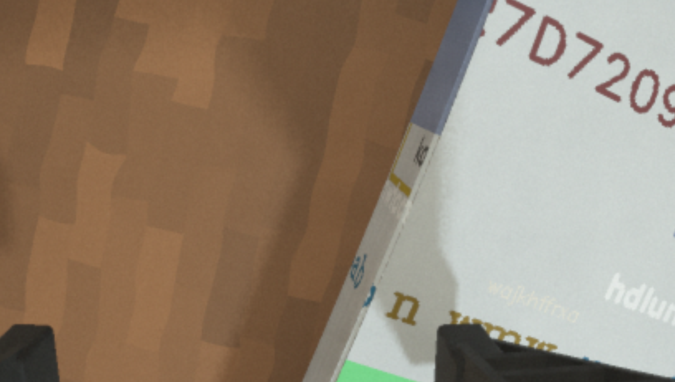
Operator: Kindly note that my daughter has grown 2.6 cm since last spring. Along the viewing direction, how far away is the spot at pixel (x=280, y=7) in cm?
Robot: 15
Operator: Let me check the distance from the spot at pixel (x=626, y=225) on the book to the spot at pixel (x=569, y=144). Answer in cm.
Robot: 2
